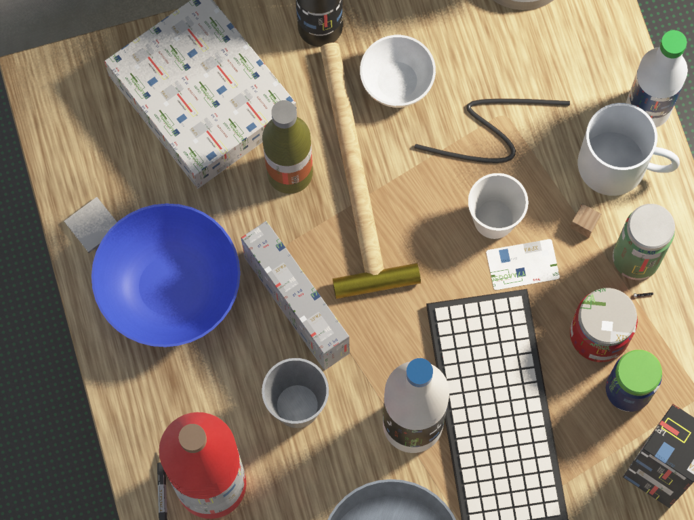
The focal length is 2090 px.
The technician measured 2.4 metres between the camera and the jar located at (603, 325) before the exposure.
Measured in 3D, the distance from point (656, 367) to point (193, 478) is 0.6 metres.
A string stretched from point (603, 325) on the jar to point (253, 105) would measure 0.5 metres.
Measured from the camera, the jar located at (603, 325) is 2.4 metres away.
